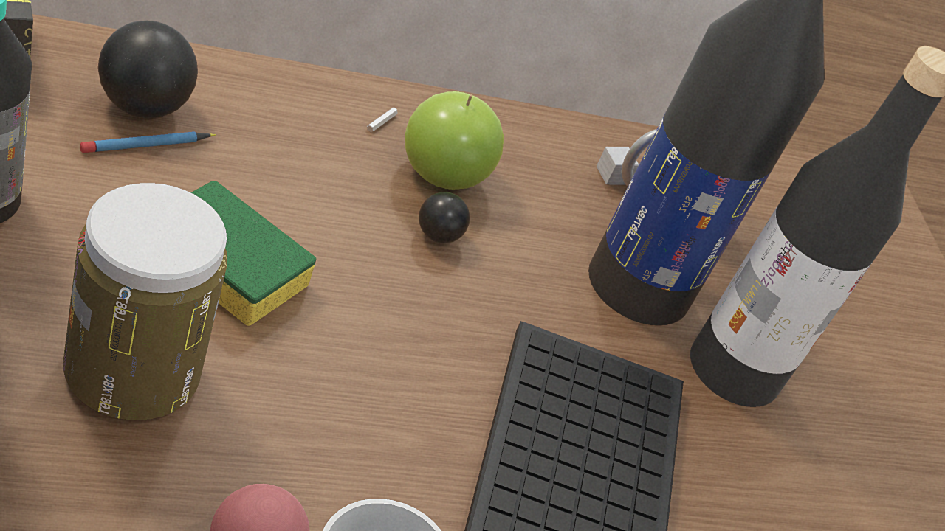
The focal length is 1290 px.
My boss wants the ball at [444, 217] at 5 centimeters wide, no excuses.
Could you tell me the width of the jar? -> Somewhere near 8.3 centimeters.
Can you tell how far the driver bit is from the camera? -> Roughly 108.5 centimeters.
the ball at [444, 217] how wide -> It's about 3.9 centimeters across.
